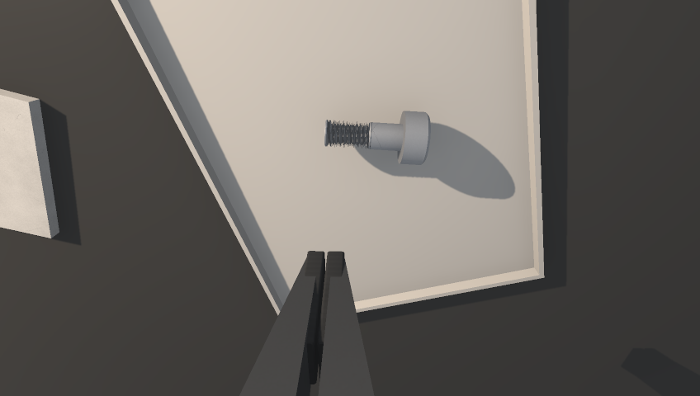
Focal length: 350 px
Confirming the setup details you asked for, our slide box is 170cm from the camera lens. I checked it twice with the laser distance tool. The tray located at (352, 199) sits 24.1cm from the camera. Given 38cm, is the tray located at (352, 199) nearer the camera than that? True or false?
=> True.
